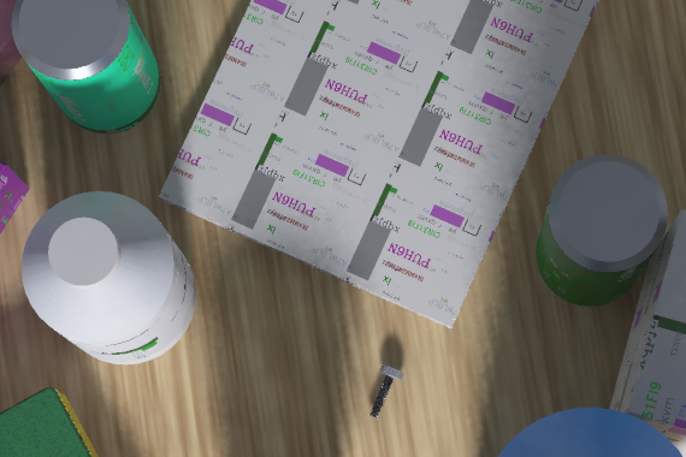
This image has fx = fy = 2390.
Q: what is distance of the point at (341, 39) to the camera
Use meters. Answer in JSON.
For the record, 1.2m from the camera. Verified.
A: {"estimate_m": 1.2}
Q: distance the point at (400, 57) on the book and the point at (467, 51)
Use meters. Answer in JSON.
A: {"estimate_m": 0.034}
